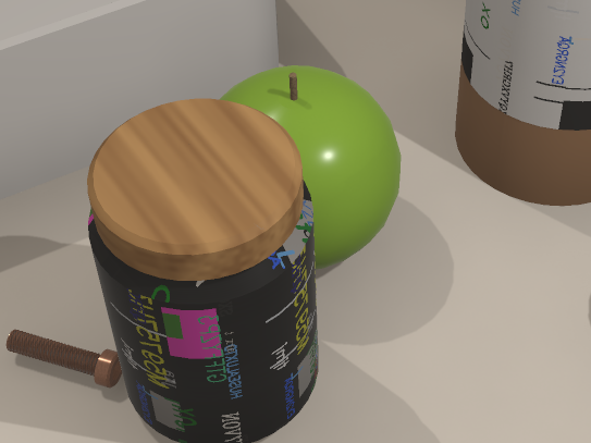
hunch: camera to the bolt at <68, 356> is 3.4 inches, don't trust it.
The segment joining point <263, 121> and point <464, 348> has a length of 4.7 inches.
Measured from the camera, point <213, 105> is 14.3 inches away.
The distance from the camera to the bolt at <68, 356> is 16.4 inches.
